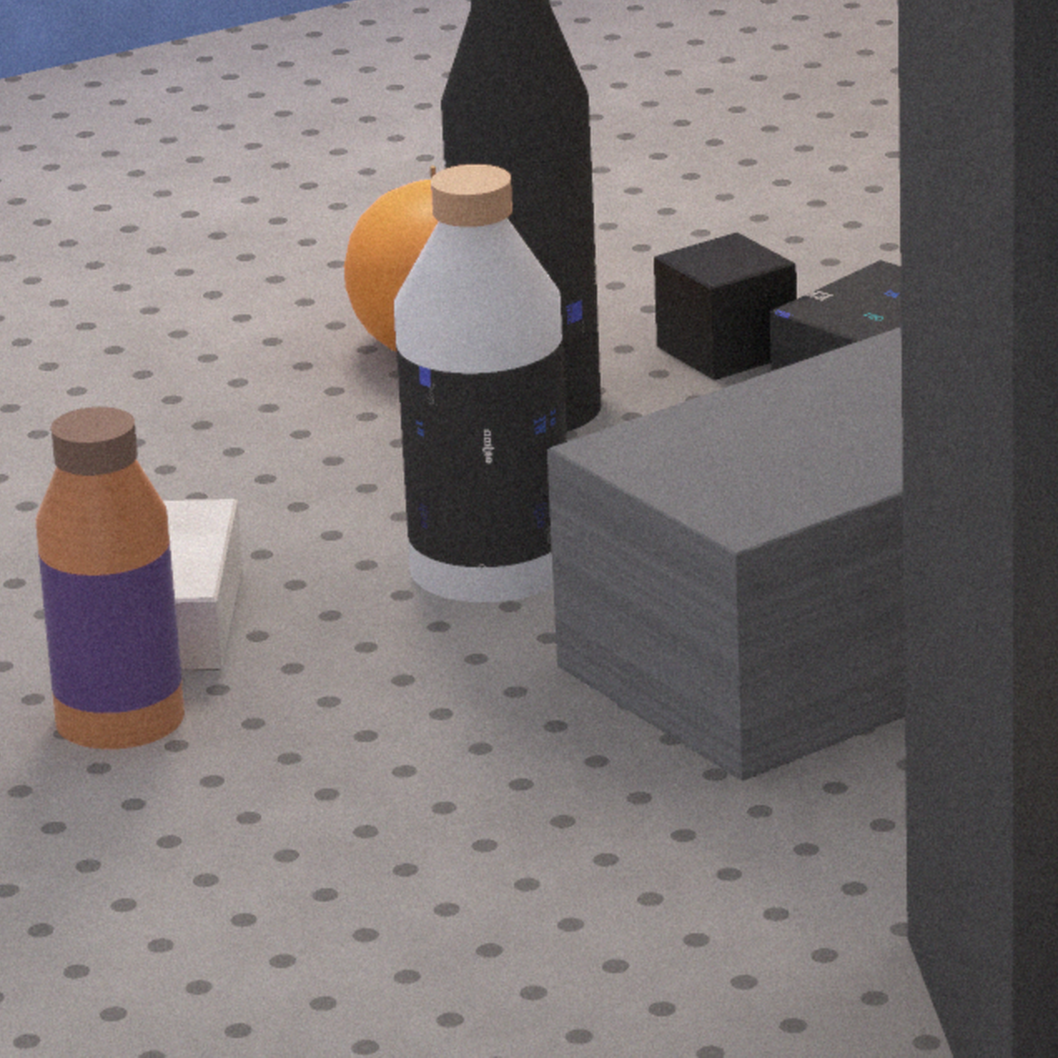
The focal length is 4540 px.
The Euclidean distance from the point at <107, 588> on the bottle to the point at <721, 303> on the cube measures 0.38 m.
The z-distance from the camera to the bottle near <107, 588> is 1.62 m.
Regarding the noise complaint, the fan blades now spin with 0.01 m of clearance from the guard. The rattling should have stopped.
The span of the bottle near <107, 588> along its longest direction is 0.13 m.
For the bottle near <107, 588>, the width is 0.05 m.
